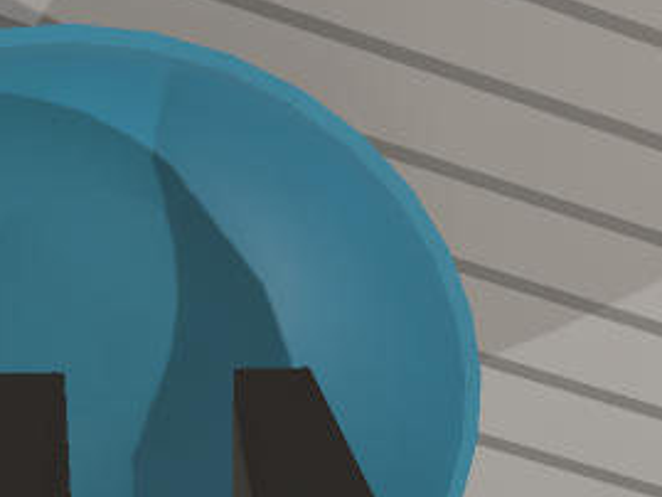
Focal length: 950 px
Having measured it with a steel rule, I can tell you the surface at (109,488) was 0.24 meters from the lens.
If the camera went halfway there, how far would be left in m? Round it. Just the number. 0.12
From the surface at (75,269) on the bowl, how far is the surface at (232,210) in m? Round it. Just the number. 0.04
